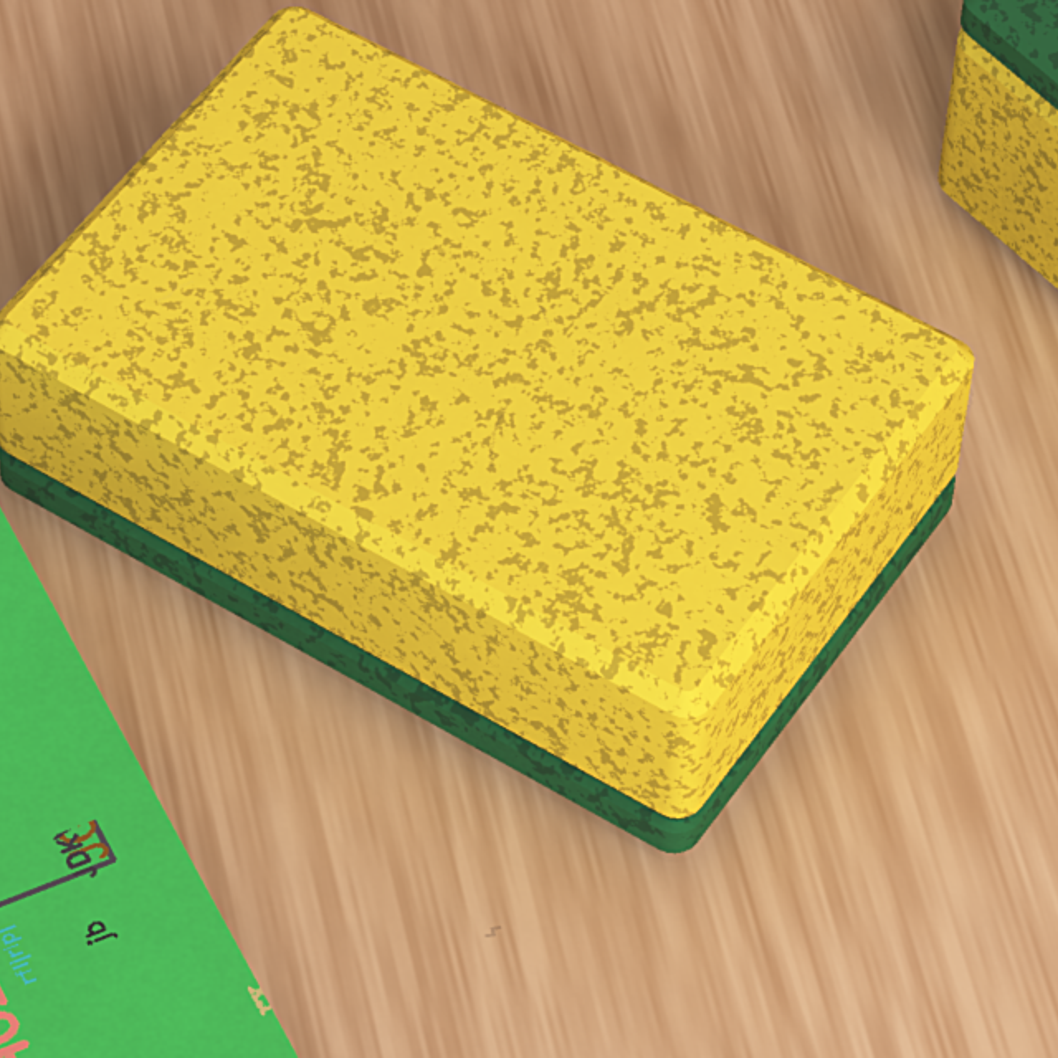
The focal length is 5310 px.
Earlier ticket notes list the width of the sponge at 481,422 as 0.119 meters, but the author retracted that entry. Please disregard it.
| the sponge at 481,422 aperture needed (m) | 0.066 |
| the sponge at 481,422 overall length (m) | 0.097 |
